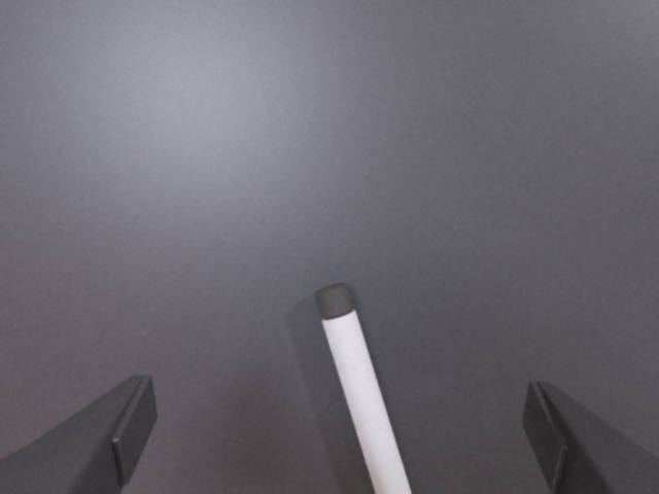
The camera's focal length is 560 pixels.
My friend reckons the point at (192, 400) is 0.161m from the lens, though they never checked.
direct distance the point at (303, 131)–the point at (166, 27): 0.053m
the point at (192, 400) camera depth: 0.182m
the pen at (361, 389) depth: 0.171m
